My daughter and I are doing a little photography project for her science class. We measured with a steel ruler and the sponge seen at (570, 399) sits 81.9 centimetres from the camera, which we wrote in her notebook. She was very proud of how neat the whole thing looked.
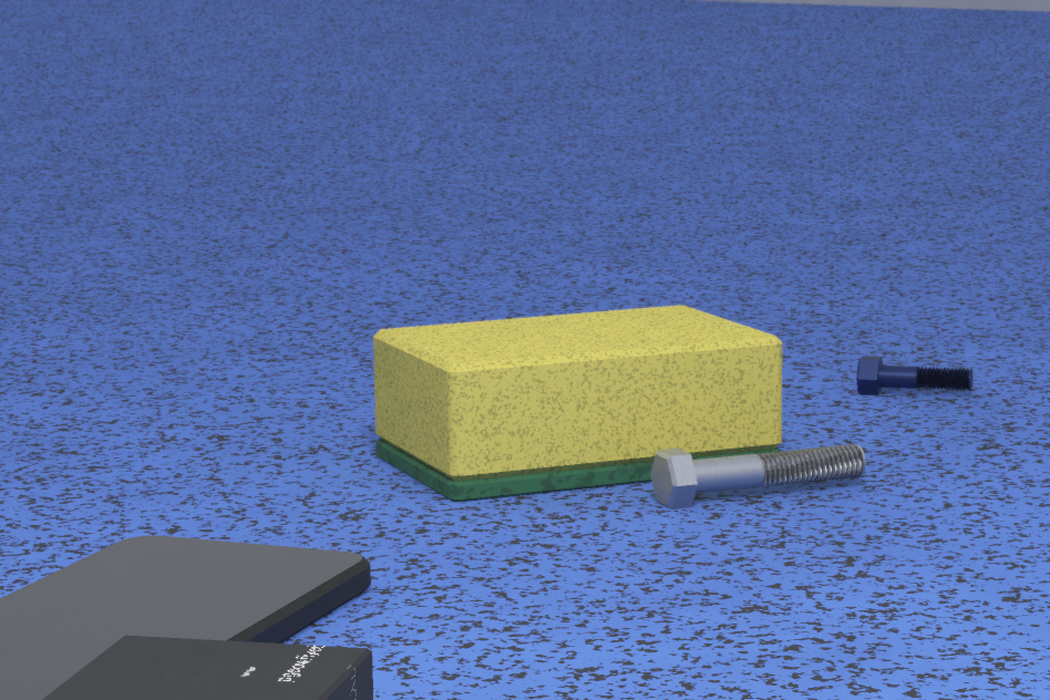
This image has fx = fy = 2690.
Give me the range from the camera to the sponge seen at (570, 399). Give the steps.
Depth = 81.9 cm (given)
There's nothing to calculate: the depth is 81.9 cm.
